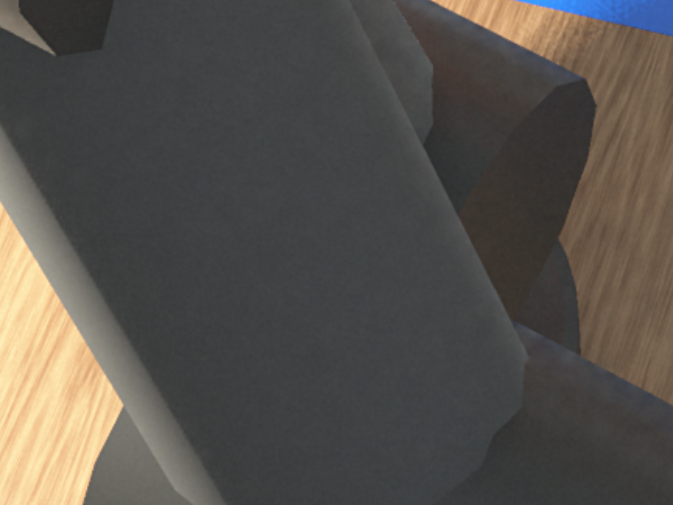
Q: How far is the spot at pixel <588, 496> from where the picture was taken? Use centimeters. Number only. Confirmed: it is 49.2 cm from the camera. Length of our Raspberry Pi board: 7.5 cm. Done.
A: 49.2
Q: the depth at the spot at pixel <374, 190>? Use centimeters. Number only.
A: 47.3
